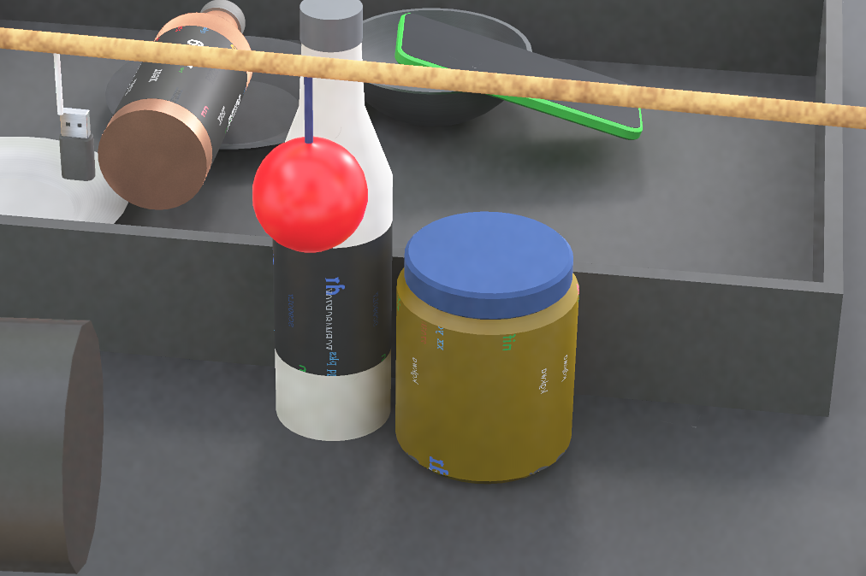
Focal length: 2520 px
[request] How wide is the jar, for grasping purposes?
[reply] approximately 0.3 feet
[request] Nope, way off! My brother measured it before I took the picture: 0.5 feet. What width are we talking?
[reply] 0.5 feet
